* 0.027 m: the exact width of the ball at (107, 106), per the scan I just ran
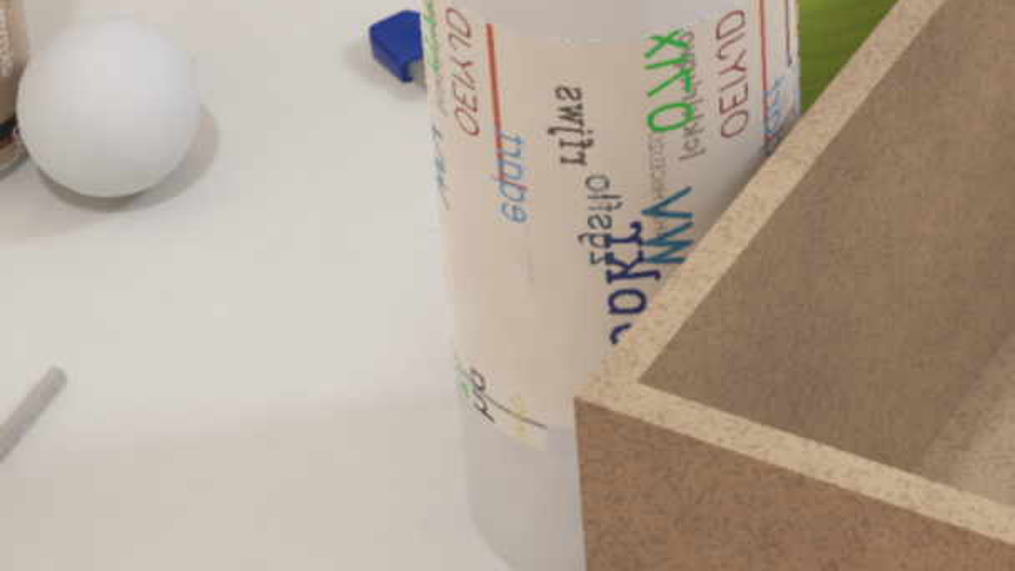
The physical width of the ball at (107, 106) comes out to 0.027 m.
